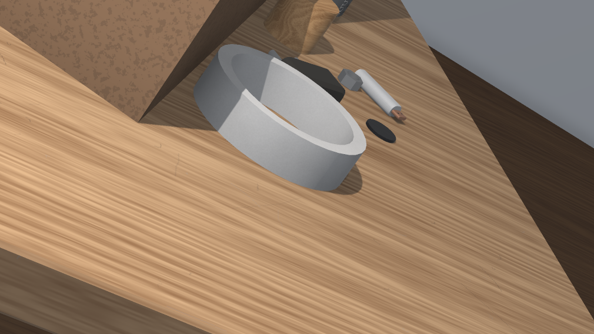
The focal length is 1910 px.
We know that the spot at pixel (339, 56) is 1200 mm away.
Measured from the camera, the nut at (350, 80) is 1153 mm away.
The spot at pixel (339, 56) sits 1200 mm from the camera.
